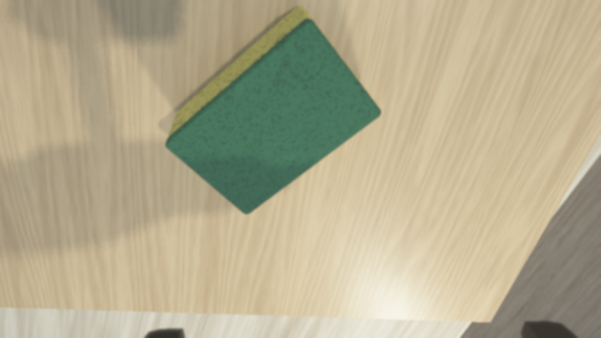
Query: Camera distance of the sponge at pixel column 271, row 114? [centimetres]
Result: approximately 18.8 cm
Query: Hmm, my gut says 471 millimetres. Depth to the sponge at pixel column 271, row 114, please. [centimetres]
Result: approximately 18.8 cm
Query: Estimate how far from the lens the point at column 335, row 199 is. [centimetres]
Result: approximately 26.4 cm
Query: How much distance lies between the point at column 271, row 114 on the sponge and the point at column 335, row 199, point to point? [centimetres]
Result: approximately 9.5 cm
